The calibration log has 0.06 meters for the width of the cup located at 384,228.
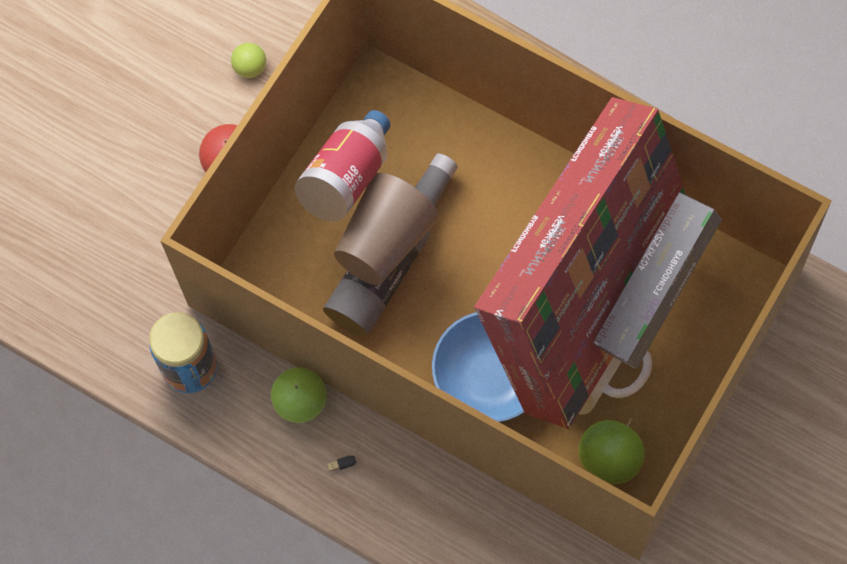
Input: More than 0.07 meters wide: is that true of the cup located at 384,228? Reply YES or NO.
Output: NO
